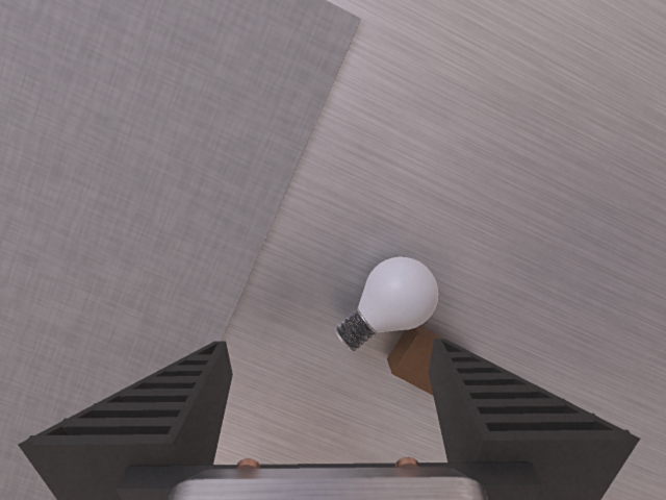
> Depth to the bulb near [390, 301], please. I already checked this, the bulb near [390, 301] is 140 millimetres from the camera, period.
140 millimetres
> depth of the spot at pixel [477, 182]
161 millimetres
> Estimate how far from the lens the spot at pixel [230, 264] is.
164 millimetres
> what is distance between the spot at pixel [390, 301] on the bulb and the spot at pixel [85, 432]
99 millimetres
